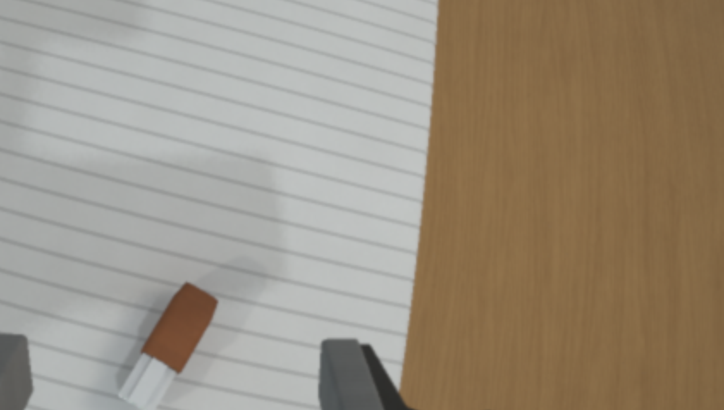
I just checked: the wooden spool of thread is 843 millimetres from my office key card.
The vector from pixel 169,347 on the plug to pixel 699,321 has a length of 1289 millimetres.
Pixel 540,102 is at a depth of 1297 millimetres.
